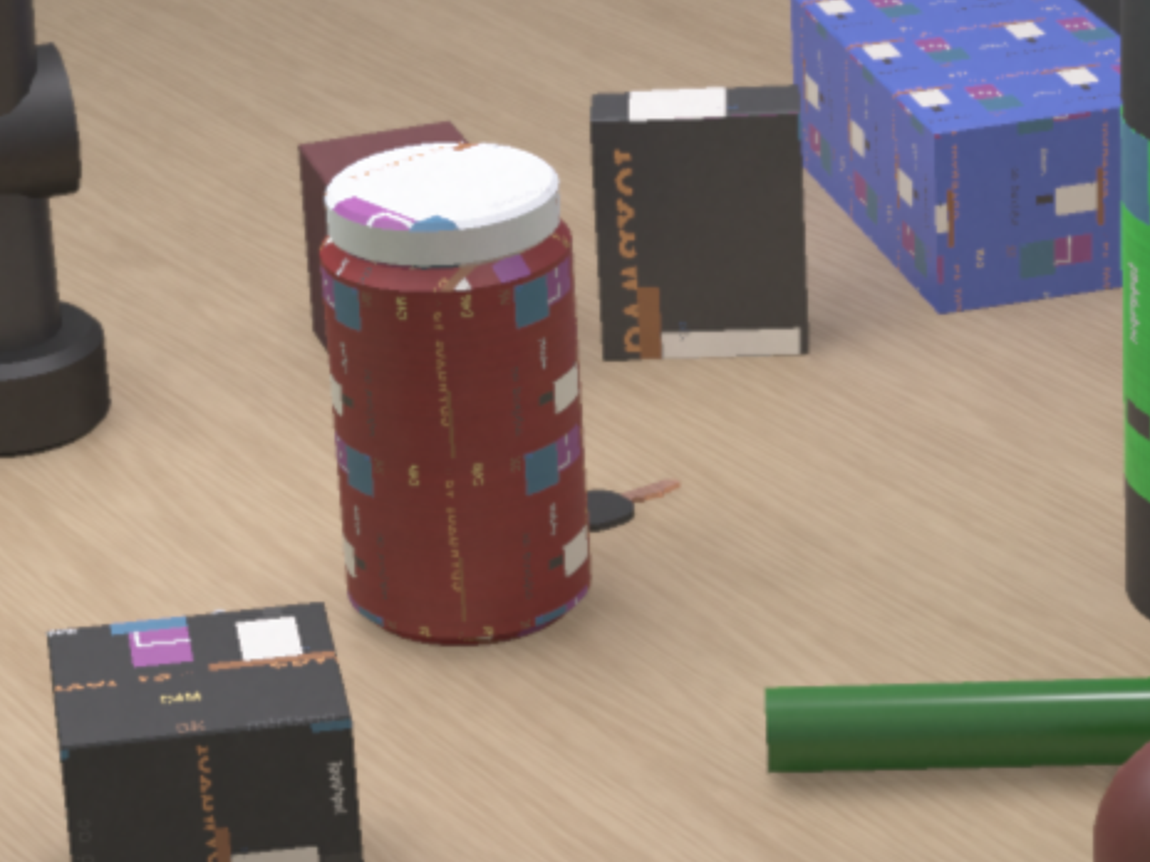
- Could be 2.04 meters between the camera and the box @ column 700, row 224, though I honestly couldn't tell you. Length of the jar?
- It measures roughly 0.15 meters.
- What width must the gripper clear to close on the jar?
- 0.07 meters
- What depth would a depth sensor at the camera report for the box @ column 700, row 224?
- Roughly 1.57 meters.
